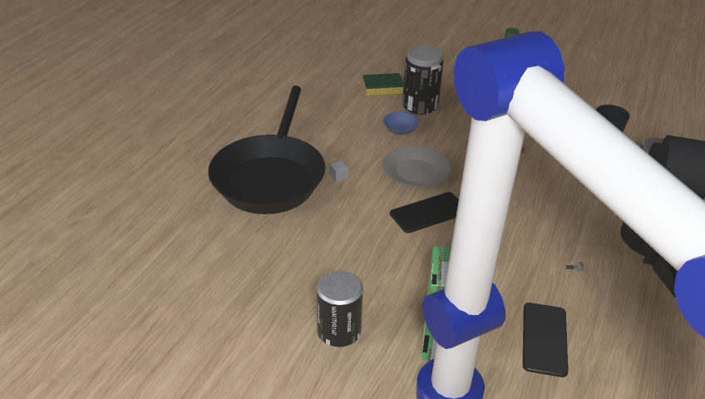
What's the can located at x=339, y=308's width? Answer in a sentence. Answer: The width across the can located at x=339, y=308 works out to 7.1 cm.
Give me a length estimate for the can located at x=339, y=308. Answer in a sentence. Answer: The overall length of the can located at x=339, y=308 works out to 12.5 cm.
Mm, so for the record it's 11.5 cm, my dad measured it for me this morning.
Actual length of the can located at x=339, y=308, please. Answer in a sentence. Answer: The true length of the can located at x=339, y=308, not its pixel size, is 11.5 cm.
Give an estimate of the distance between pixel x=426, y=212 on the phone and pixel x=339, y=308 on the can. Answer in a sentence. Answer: Measured point to point, pixel x=426, y=212 on the phone and pixel x=339, y=308 on the can are 35.9 cm apart.
